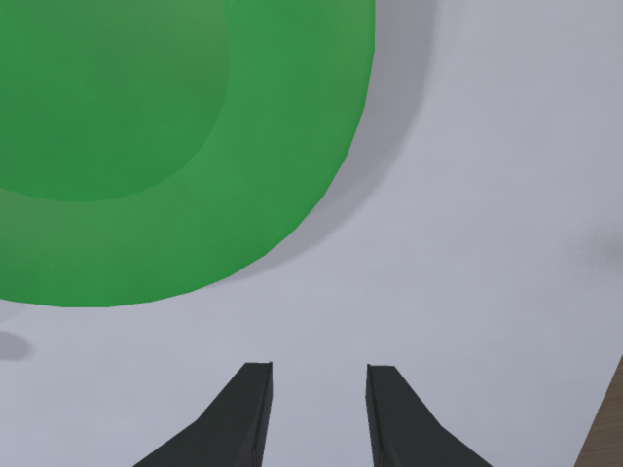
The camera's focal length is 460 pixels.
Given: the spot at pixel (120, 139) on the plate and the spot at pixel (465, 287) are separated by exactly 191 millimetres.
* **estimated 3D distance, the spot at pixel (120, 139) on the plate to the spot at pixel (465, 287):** 191 millimetres
